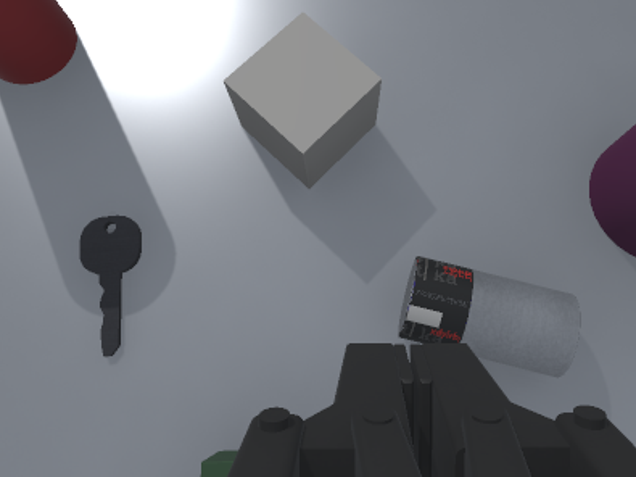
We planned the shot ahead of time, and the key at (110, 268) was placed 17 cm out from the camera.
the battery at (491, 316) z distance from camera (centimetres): 14.3
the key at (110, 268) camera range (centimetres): 17
